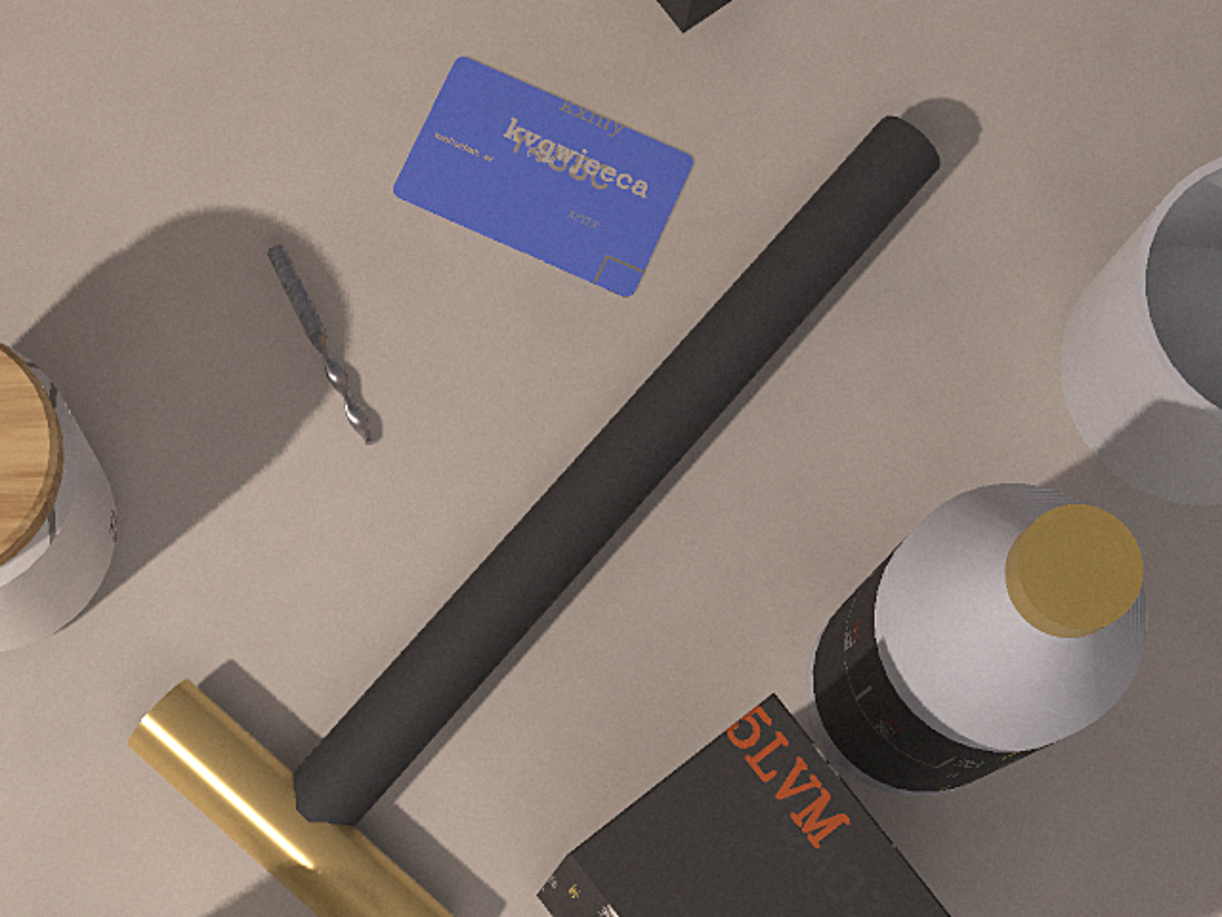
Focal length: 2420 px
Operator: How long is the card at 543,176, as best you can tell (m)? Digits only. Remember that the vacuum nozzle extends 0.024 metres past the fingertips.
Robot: 0.085
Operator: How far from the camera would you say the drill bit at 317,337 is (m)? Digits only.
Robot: 0.772
